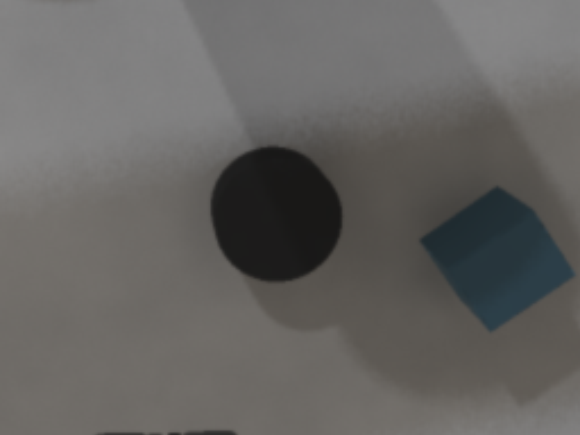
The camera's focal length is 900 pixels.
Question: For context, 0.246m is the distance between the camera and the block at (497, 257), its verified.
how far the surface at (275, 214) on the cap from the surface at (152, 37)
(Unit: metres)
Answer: 0.058

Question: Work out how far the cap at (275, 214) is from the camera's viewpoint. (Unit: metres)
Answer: 0.245

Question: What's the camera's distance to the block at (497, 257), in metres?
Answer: 0.246

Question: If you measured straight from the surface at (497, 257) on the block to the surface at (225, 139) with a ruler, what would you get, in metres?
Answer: 0.08

